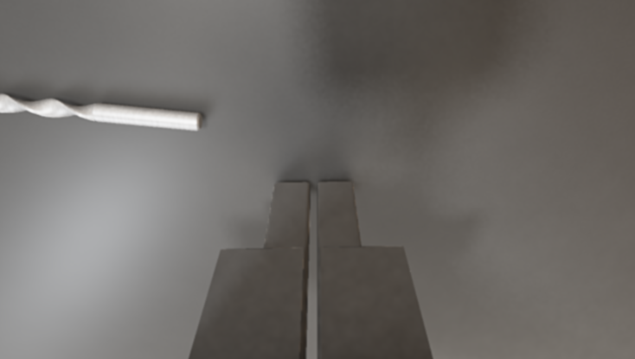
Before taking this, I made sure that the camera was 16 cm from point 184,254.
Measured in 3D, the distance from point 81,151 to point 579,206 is 20.4 cm.
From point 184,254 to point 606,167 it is 18.7 cm.
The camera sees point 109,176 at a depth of 12.9 cm.
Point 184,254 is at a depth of 16 cm.
